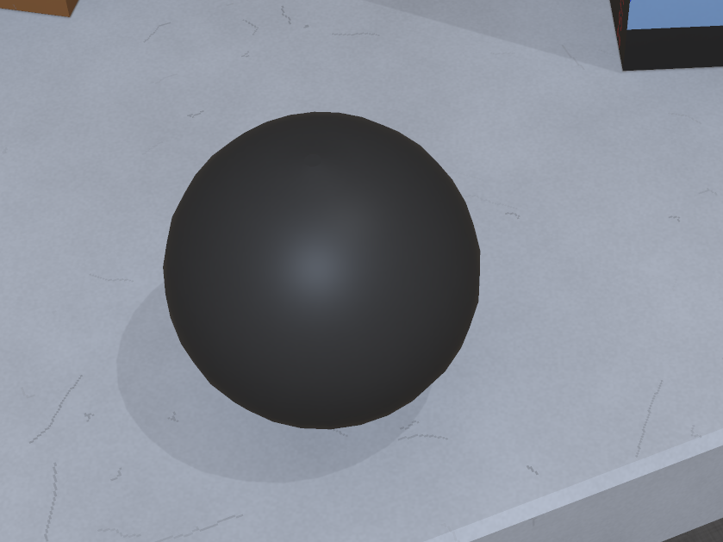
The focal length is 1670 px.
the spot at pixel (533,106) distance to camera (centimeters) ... 34.2
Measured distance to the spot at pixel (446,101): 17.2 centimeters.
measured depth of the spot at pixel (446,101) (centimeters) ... 17.2
